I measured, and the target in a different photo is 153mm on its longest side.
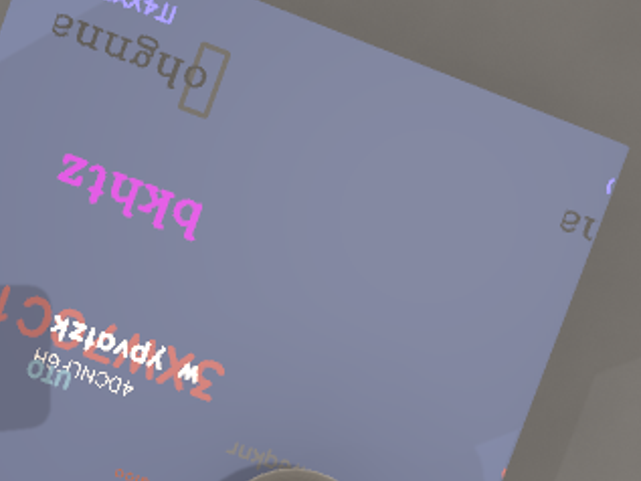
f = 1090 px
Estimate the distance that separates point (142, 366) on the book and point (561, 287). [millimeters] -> 107mm
